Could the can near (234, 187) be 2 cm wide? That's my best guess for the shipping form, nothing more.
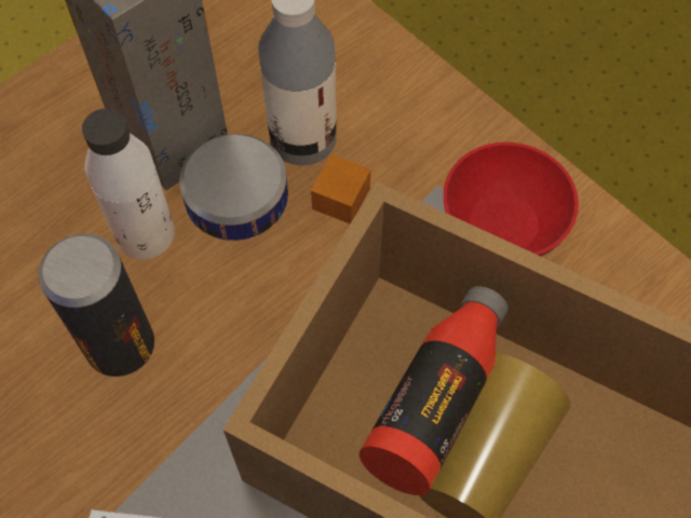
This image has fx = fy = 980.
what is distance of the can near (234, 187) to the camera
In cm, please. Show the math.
Actual size ≈ 8.2 cm
Opposite edges: (182, 195), (286, 178)
Size in pixels = √((286 - 182)² + (195 - 178)²) = 105 px
Distance from the camera = focal length · actual size / size in pixels = 980 · 8.2 / 105 = 76.5 cm
